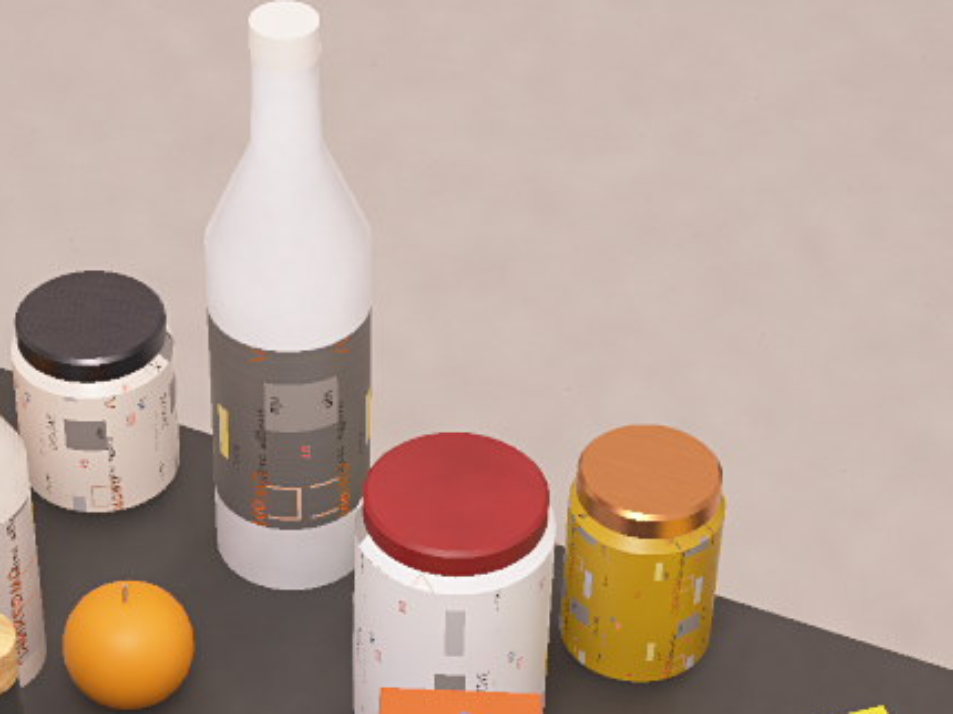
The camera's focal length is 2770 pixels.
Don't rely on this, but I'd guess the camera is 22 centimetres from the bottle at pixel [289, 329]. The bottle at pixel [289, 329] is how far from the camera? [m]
1.24 m
